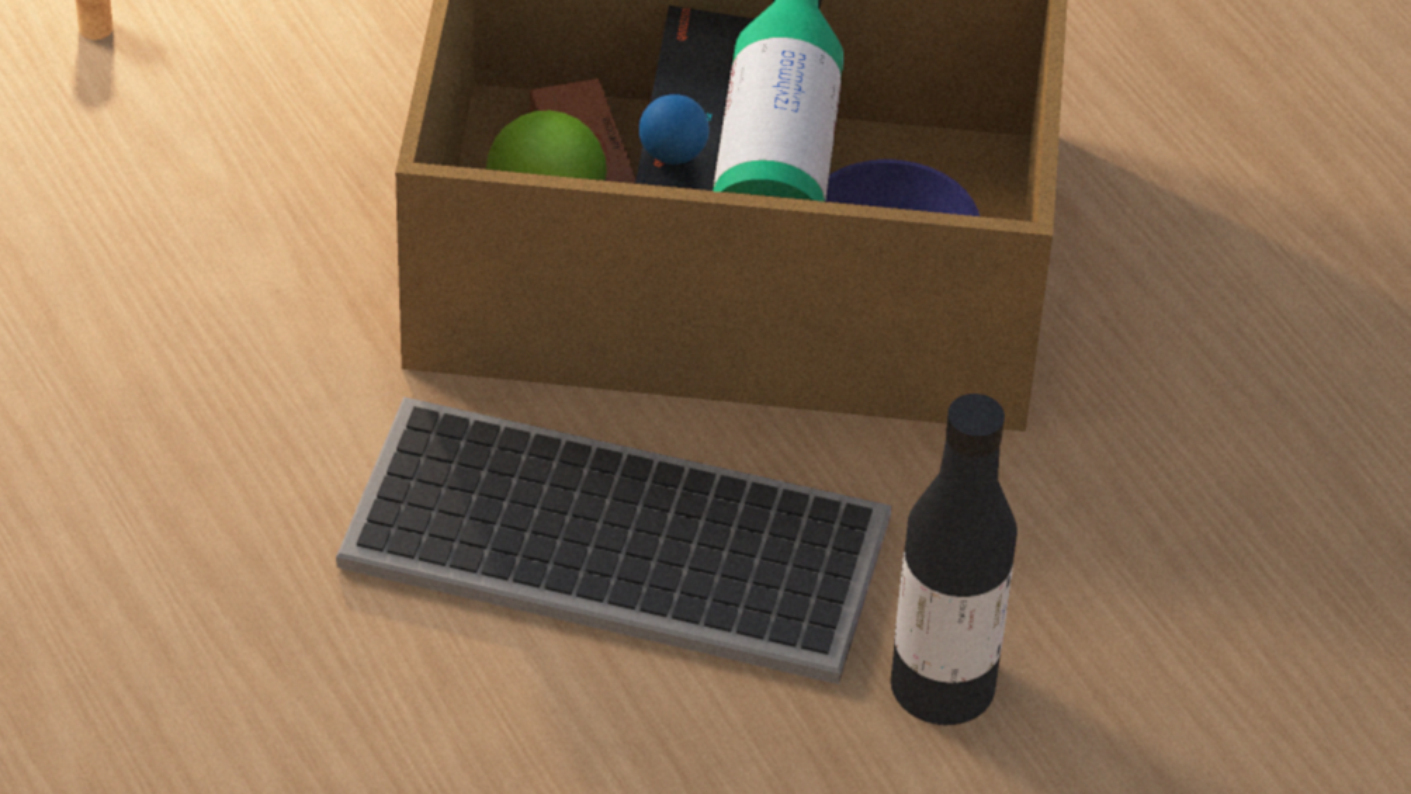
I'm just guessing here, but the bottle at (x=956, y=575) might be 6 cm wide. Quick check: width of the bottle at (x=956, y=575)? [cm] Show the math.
Depth ≈ 220.2 cm
Edge pixels: (904, 553), (1012, 565)
Apparent size = sqrt((1012 - 904)^2 + (565 - 553)^2) = 109 px
Focal length ≈ 4060 px
Real size = depth * apparent size / focal length = 220.2 * 109 / 4060 = 5.9 cm
